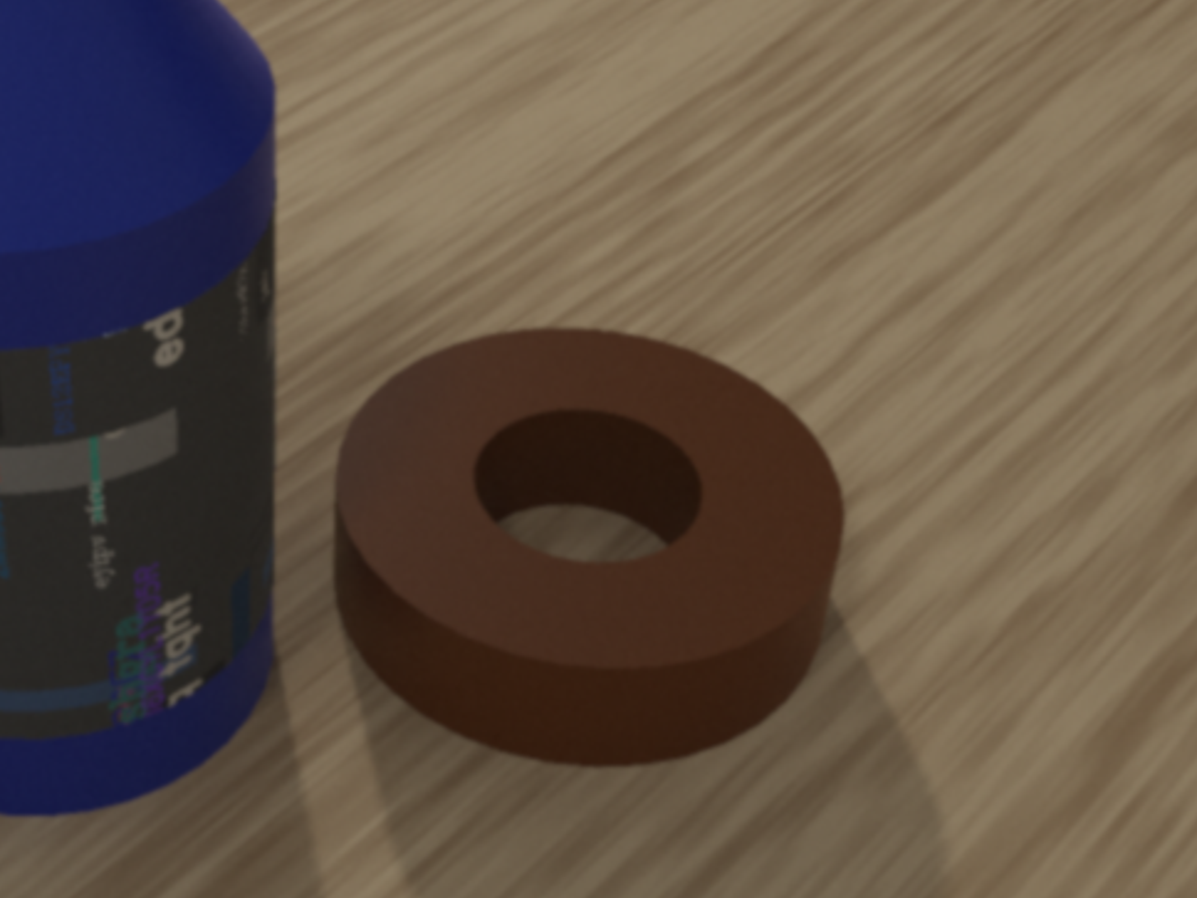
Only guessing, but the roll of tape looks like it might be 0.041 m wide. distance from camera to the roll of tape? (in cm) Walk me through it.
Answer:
Real size ≈ 6.7 cm
Endpoints: (335, 506), (830, 588)
Size in pixels = √((830 − 335)² + (588 − 506)²) = 502 px
Focal length ≈ 2210 px
Depth = focal length × real size / size in pixels = 2210 × 6.7 / 502 = 29.5 cm
